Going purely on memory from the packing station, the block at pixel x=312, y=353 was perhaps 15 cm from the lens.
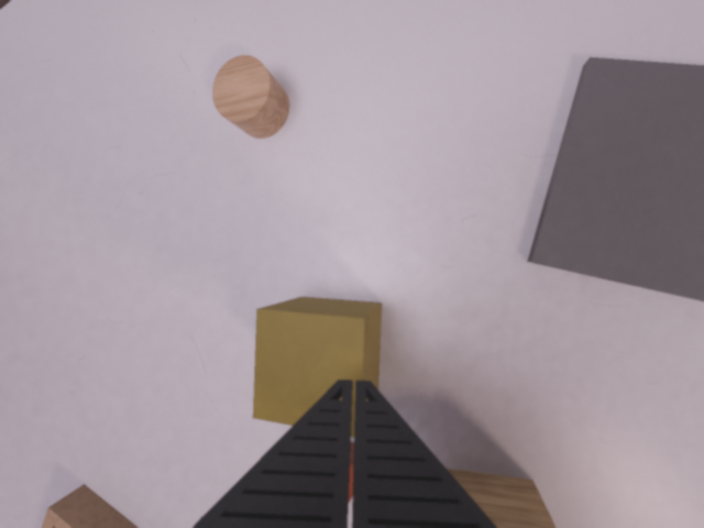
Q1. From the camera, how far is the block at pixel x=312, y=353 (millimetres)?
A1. about 114 millimeters

